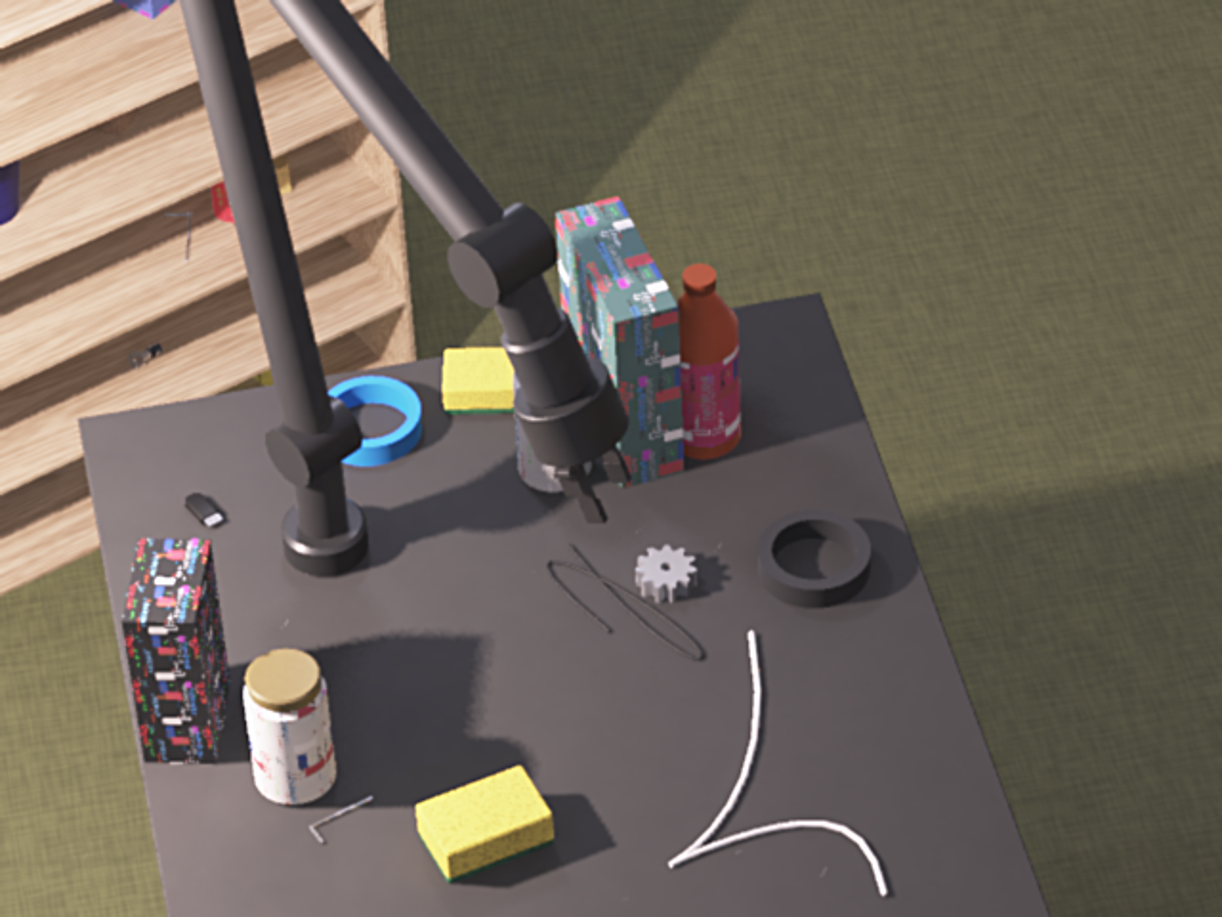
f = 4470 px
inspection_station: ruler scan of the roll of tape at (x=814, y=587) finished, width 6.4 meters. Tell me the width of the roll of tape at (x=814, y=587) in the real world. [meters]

That 6.4 meters doesn't fit this picture. I'd estimate 0.1 meters.

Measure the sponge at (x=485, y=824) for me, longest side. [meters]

0.1 meters

